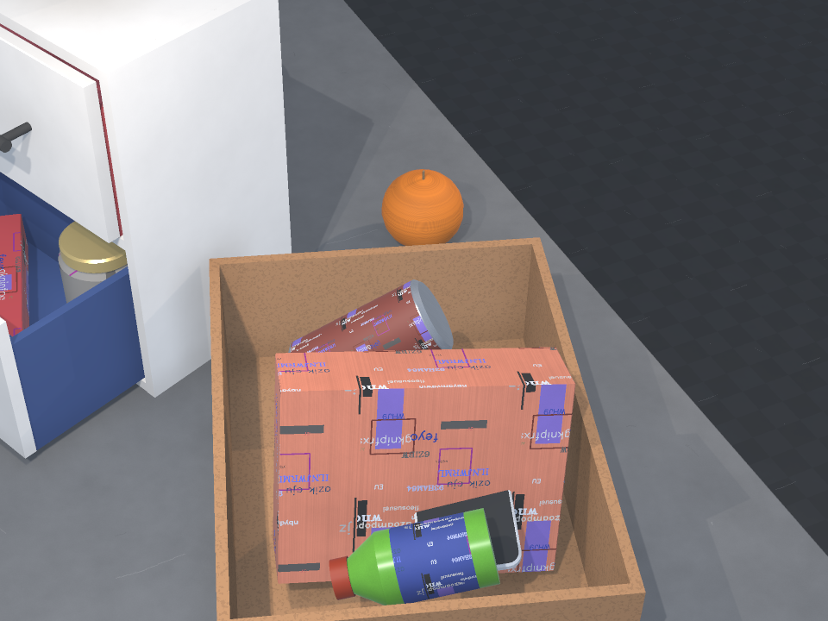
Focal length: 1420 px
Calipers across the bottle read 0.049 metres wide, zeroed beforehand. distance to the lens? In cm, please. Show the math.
Actual span ≈ 4.9 cm (your figure)
Edge pixels: (403, 526), (420, 601)
Apparent span = √((420 - 403)² + (601 - 526)²) = 77 px
Depth = focal length × actual span / apparent span = 1420 × 4.9 / 77 = 90.4 cm
